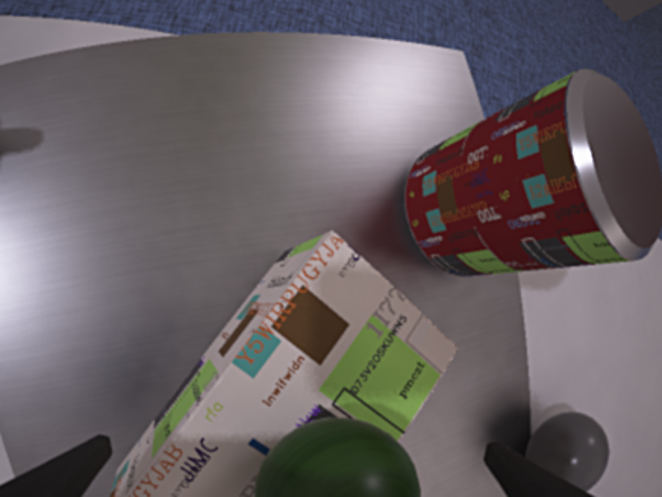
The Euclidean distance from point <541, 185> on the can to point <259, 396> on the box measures 0.114 m.
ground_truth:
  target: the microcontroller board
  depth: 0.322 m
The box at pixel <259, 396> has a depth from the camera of 0.114 m.
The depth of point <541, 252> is 0.144 m.
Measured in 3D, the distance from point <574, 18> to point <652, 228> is 2.189 m.
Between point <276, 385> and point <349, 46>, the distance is 0.184 m.
